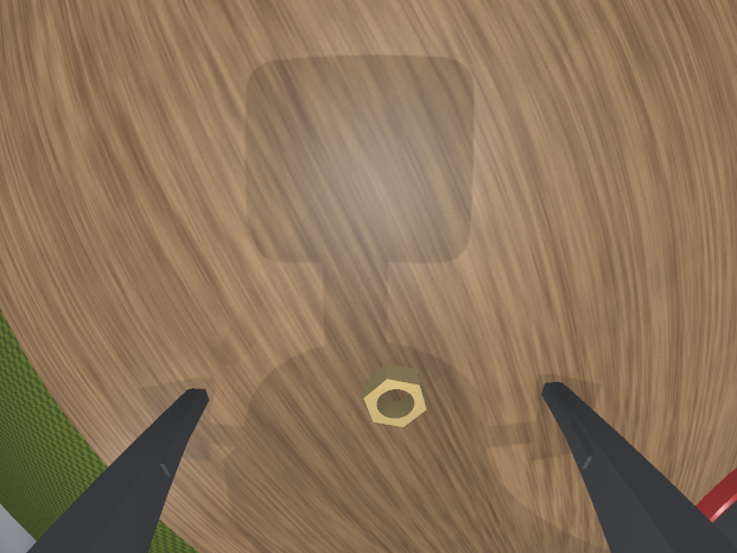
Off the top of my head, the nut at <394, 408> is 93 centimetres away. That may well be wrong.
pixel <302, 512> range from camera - 12.8 centimetres
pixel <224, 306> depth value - 9.9 centimetres
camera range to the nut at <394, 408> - 10.4 centimetres
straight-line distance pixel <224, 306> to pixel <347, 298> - 3.6 centimetres
